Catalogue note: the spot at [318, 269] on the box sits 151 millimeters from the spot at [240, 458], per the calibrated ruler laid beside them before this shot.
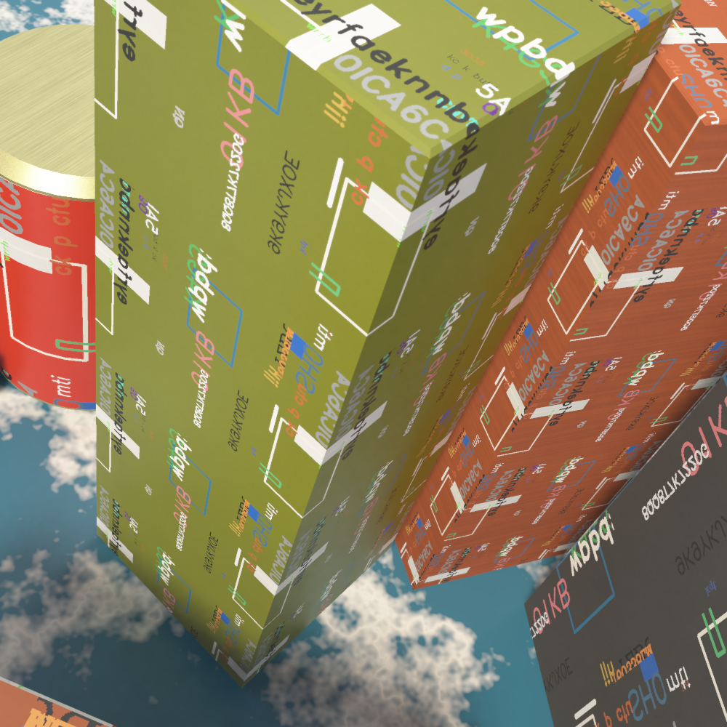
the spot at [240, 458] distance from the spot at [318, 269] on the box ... 151 millimeters
